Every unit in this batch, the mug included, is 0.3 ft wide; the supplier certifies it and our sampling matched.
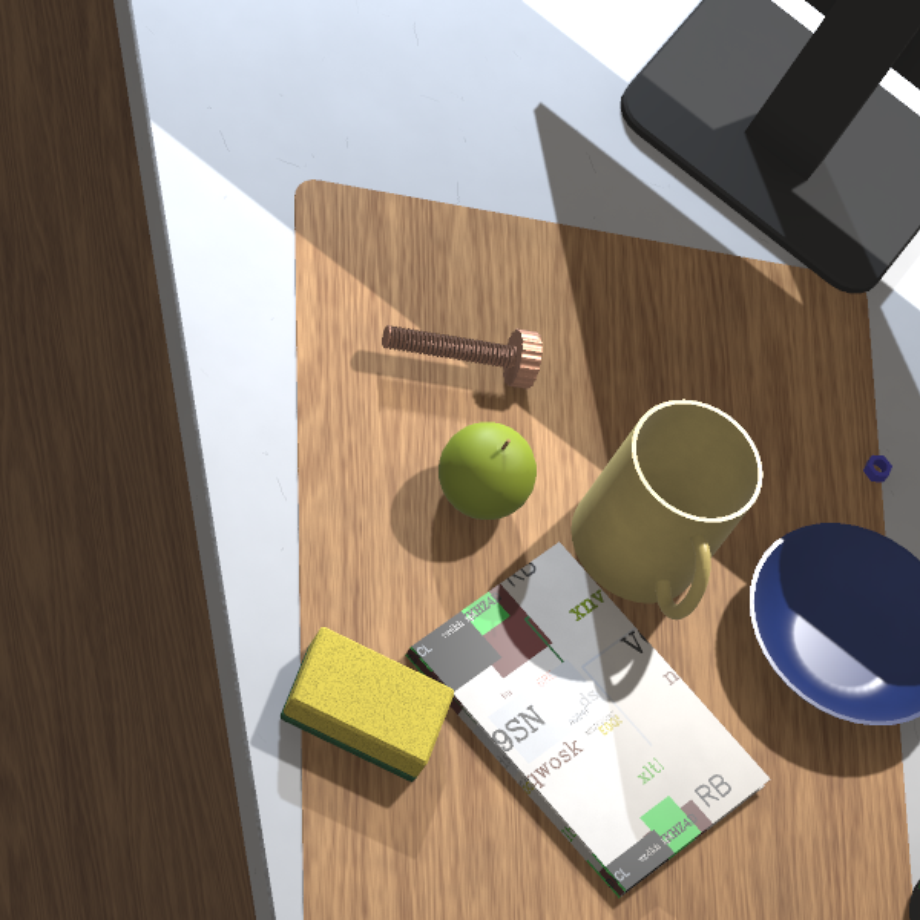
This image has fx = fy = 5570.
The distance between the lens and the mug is 11.7 ft.
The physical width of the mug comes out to 0.3 ft.
